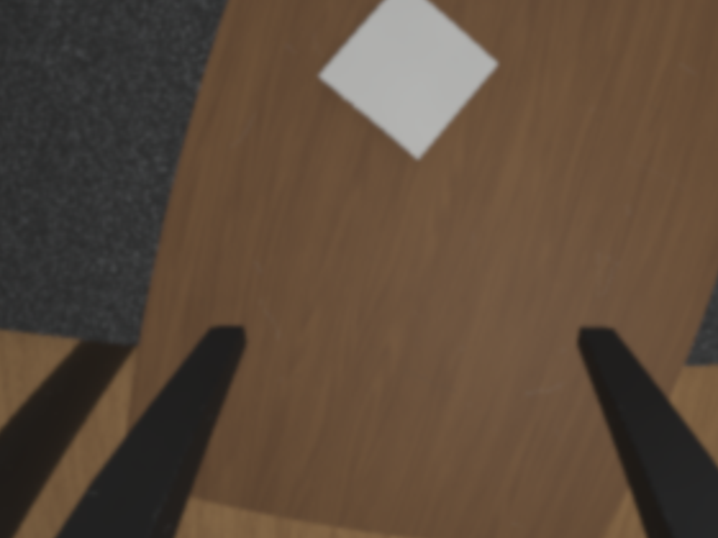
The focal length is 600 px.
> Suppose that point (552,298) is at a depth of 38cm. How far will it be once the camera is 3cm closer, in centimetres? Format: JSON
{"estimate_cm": 35}
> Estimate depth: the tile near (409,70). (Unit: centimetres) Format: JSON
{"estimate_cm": 33}
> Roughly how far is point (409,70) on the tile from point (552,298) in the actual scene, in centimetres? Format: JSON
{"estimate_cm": 18}
